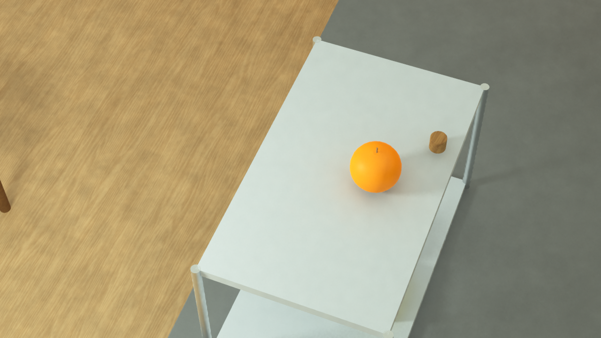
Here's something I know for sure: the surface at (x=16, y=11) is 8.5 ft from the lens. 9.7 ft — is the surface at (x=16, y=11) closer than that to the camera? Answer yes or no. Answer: yes
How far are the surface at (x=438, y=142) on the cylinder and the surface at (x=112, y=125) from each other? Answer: approx. 3.9 ft
